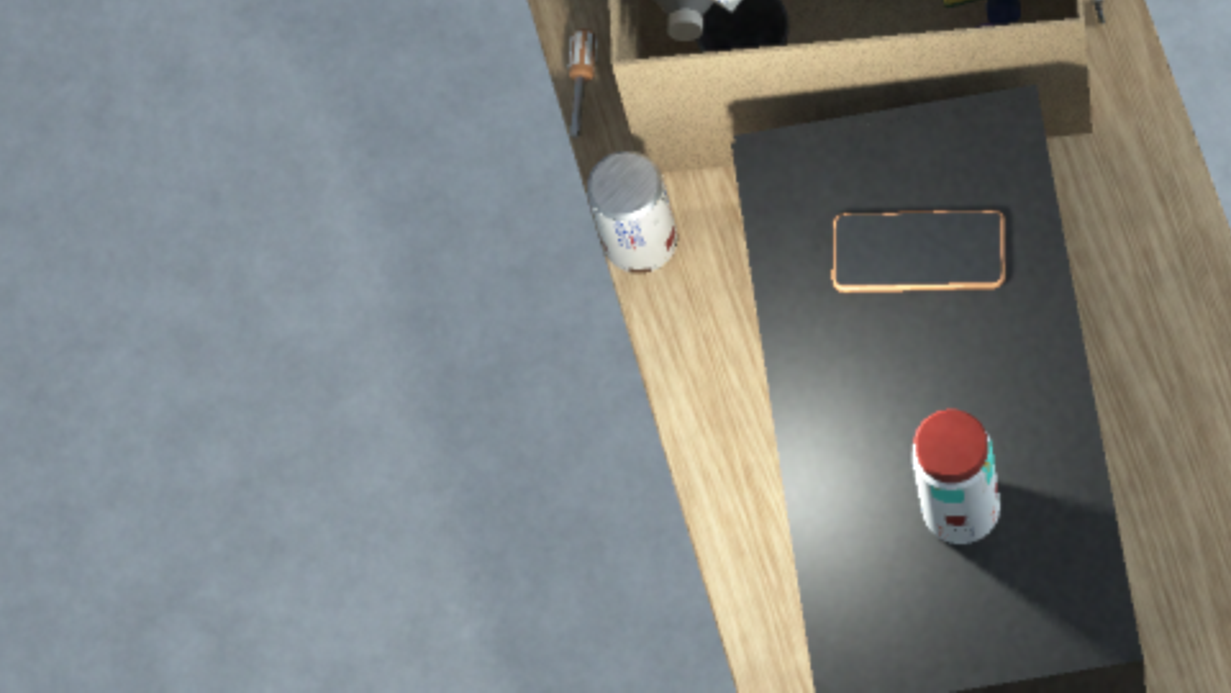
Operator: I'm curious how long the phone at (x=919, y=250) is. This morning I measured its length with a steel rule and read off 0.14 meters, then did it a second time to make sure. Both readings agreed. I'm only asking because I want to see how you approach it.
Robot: 0.14 meters
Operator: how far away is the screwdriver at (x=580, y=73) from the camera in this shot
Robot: 4.07 meters
